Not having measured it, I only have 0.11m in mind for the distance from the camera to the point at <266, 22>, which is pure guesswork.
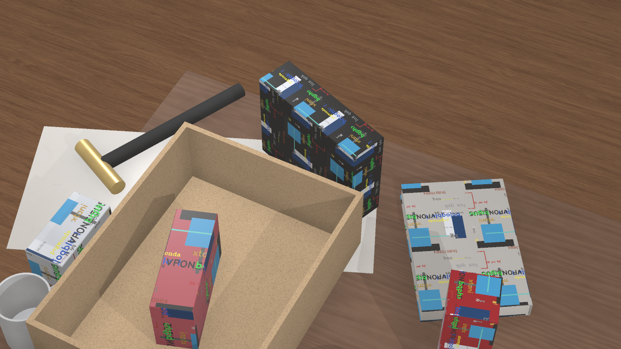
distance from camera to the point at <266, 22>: 2.95m.
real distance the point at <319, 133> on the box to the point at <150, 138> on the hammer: 0.32m.
